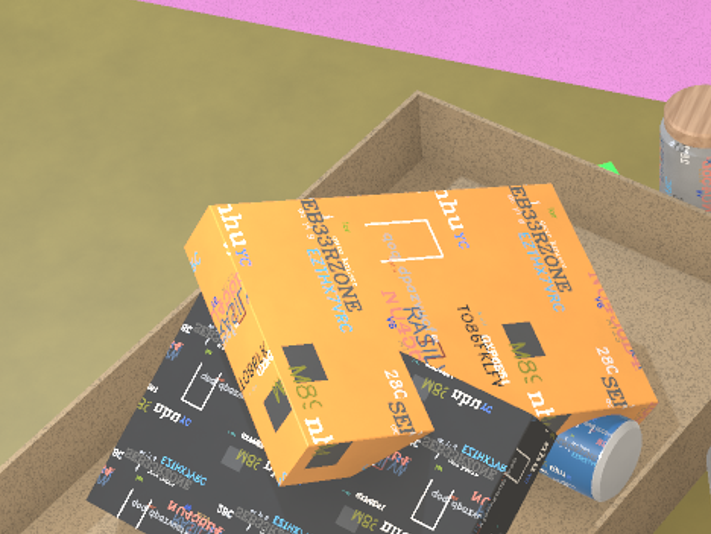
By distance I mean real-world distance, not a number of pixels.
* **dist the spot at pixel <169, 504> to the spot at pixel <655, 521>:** 0.36 metres.
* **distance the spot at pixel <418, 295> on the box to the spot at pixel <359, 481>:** 0.15 metres.
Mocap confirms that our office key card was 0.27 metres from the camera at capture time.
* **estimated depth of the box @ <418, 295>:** 1.86 metres.
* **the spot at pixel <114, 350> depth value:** 2.07 metres.
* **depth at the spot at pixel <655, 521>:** 1.88 metres.
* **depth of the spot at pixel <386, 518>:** 1.79 metres.
